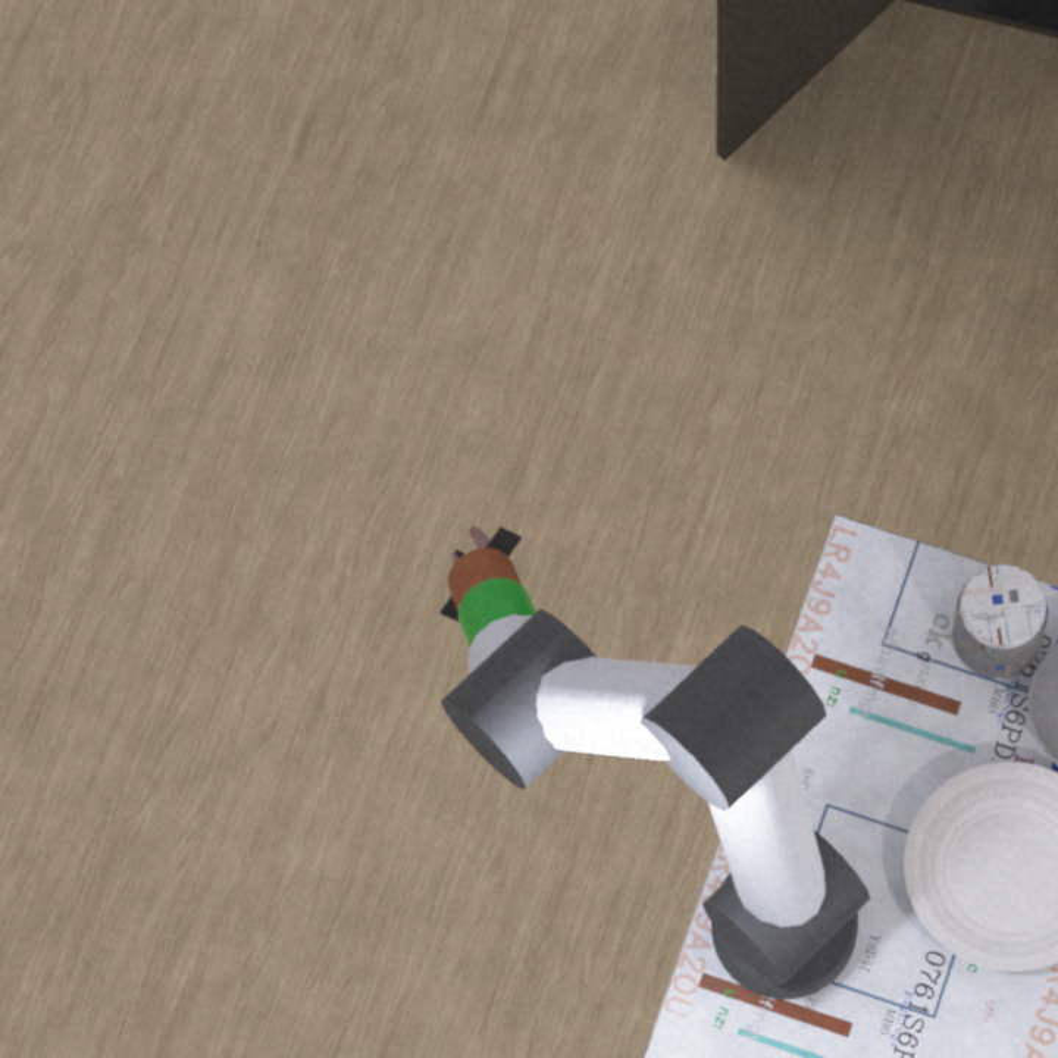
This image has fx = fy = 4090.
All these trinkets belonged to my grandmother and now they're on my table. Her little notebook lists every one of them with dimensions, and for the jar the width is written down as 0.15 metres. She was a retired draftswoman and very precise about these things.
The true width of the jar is 0.15 metres.
